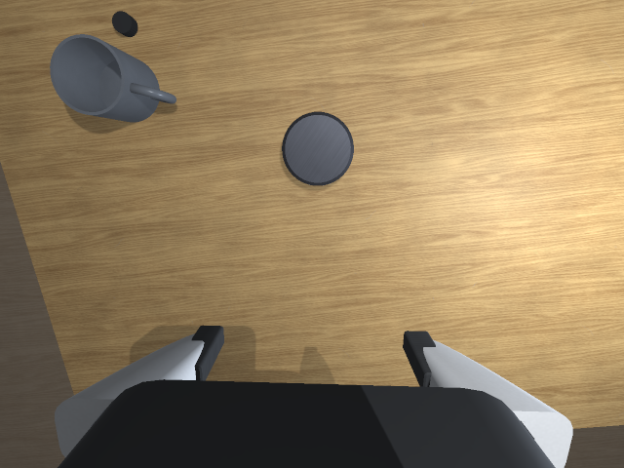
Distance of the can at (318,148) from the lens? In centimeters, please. 39.3
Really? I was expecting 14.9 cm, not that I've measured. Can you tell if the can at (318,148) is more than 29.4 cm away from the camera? yes
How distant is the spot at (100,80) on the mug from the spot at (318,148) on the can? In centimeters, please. 28
